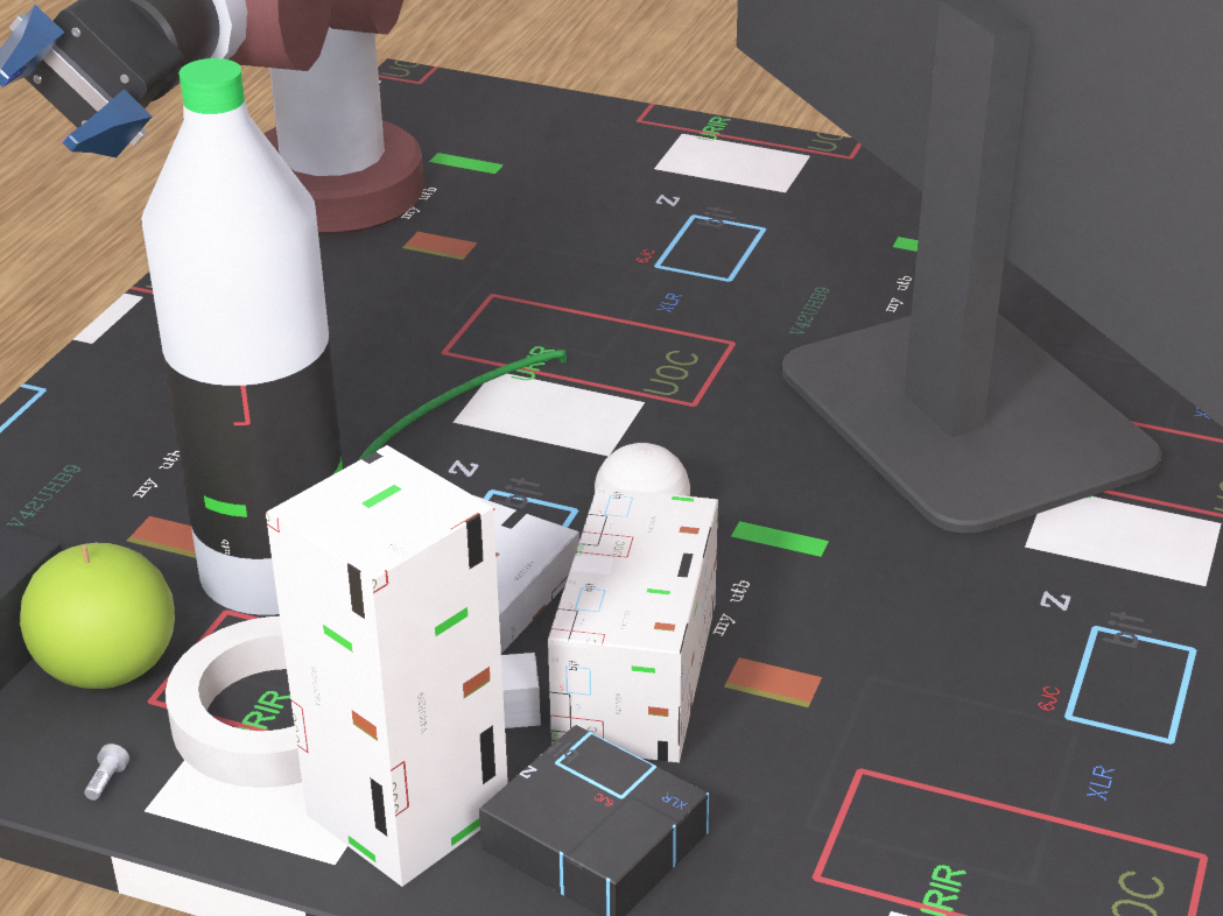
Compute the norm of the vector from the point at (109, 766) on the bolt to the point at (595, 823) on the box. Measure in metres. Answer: 0.257 meters
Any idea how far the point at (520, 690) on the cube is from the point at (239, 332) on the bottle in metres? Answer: 0.235 meters
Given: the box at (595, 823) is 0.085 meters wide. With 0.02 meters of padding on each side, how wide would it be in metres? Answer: 0.125 meters
